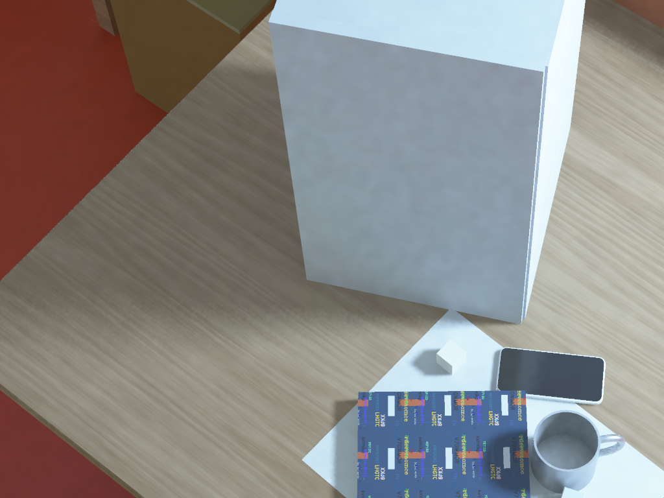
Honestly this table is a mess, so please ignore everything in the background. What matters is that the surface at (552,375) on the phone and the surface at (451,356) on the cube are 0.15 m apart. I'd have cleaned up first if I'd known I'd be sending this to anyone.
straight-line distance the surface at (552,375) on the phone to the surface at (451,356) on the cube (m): 0.15
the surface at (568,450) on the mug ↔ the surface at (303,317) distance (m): 0.45
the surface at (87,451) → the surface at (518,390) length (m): 0.64
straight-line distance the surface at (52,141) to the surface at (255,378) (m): 1.42
